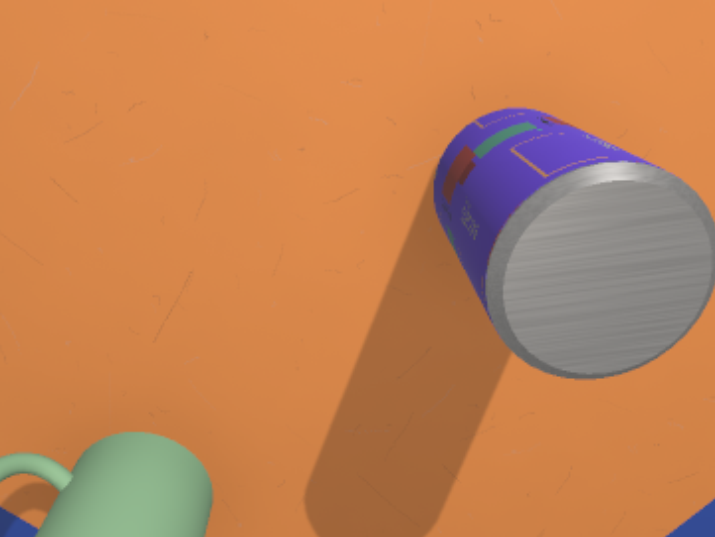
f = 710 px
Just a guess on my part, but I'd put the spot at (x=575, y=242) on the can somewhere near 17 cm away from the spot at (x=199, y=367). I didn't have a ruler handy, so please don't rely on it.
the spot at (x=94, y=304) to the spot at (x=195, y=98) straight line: 10.8 cm
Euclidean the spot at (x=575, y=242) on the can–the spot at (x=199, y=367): 20.6 cm
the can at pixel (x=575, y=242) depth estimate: 19.9 cm
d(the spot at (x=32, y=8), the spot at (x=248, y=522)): 26.6 cm
